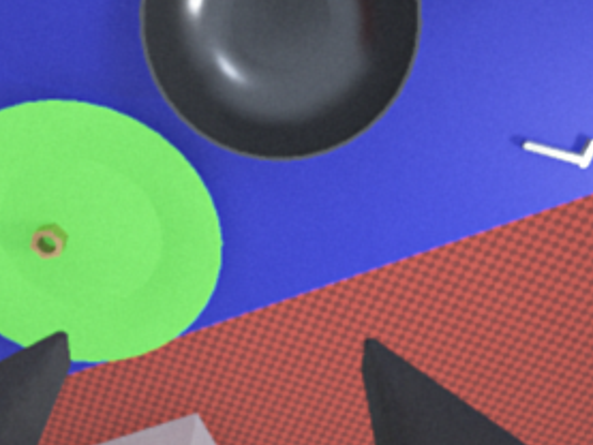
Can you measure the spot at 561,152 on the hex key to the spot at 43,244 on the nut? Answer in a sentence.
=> My estimate is 436 mm.
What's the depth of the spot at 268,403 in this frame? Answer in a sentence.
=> The spot at 268,403 sits about 1652 mm away.
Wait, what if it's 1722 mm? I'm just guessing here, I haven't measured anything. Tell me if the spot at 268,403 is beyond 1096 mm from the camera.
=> yes
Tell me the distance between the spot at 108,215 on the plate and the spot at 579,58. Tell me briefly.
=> ~397 mm
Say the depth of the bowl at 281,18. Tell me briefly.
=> Somewhere near 403 mm.
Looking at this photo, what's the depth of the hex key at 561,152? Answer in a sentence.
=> It's 452 mm away.
